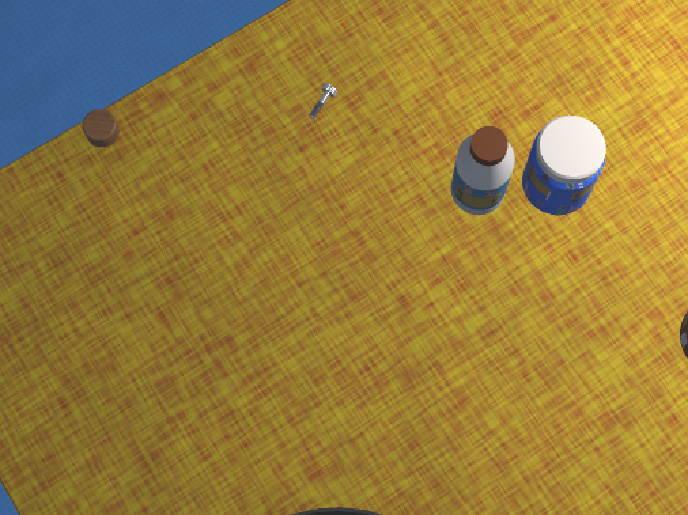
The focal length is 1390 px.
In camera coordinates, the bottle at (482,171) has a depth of 1135 mm.
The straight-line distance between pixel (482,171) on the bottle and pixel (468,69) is 163 mm.
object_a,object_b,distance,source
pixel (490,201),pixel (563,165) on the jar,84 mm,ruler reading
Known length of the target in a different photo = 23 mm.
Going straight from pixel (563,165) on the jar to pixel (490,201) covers 84 mm.
